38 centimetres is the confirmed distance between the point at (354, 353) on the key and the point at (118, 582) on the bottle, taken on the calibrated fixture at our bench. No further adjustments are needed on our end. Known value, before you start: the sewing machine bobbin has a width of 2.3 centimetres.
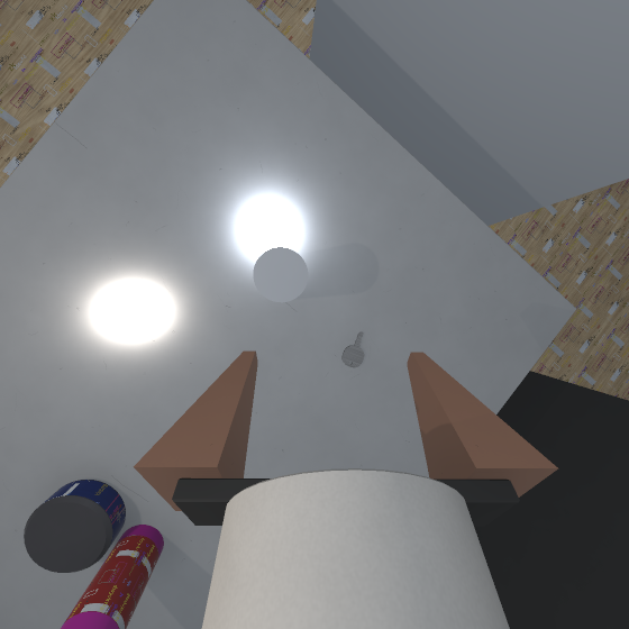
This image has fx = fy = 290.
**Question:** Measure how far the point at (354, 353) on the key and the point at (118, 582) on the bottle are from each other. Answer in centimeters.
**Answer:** I'll go with the given 38 centimetres.

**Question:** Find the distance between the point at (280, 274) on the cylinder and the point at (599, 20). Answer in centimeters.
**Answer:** 60.7 centimetres

